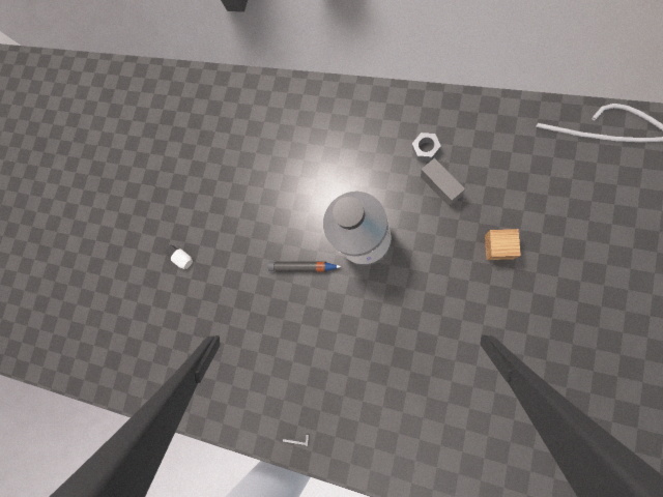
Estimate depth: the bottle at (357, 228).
Approximately 0.372 metres

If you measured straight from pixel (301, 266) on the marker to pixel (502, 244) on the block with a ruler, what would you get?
Approximately 0.25 metres

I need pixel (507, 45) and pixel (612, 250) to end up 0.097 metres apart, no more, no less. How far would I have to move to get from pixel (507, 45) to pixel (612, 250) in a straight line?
Approximately 1.376 metres

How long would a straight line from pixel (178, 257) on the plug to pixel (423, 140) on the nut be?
Approximately 0.375 metres

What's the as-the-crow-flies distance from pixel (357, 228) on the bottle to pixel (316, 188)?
Approximately 0.173 metres

